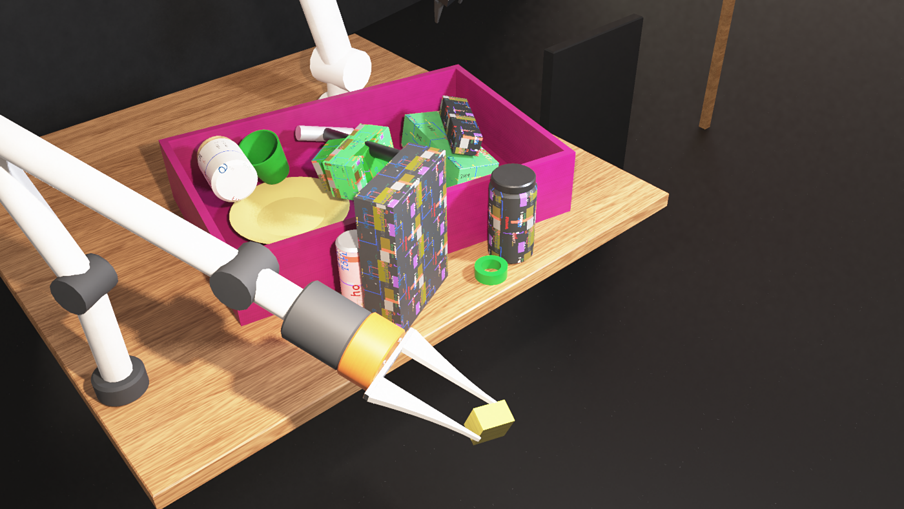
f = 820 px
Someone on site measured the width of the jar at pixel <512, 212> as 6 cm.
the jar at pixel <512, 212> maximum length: 13 cm
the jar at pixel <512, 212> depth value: 104 cm
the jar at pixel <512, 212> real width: 6 cm
